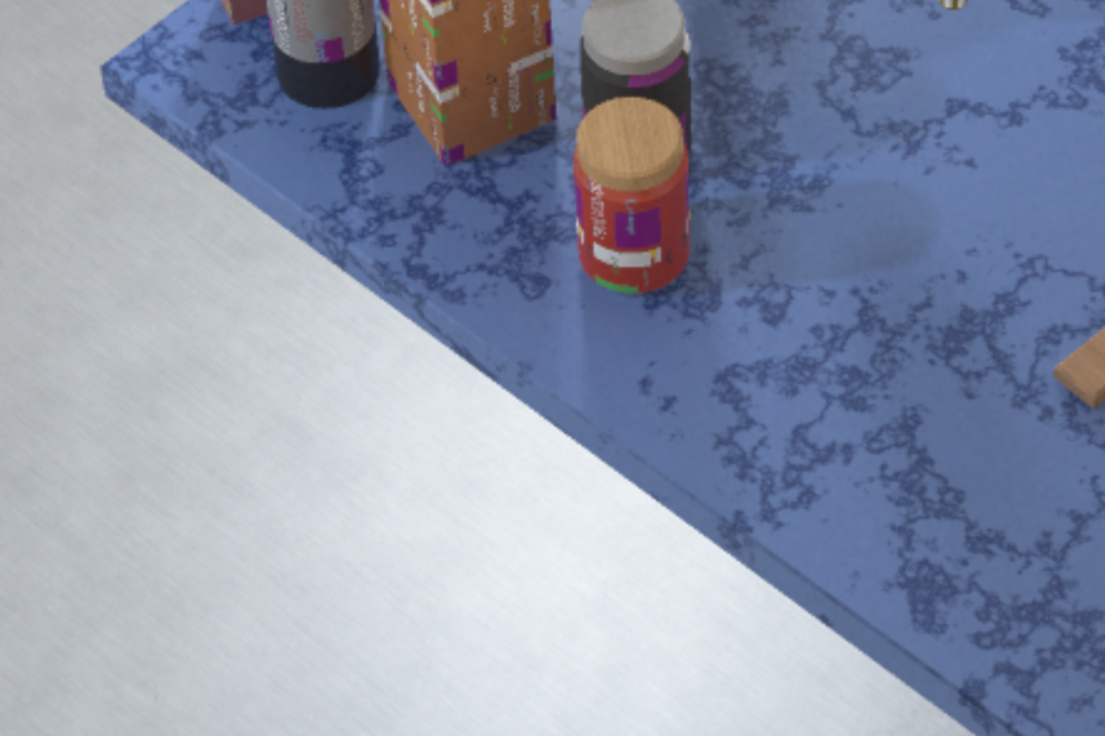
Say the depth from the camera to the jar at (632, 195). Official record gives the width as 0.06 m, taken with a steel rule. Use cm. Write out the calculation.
Actual size ≈ 6.0 cm, as given
Edges: (577, 197), (687, 193)
Size in the image = √((687 − 577)² + (197 − 193)²) = 110 px
Focal length ≈ 4260 px
Depth = focal length × actual size ÷ size in the image = 4260 × 6.0 ÷ 110 = 232.4 cm
